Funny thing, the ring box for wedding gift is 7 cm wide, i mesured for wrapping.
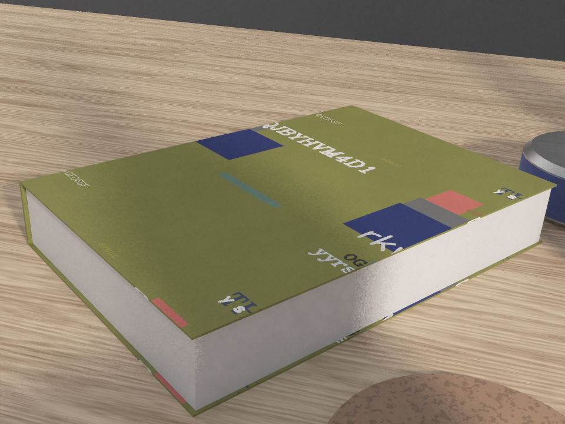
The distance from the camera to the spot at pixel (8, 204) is 40 cm.
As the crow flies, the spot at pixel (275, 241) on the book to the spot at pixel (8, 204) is 18 cm.
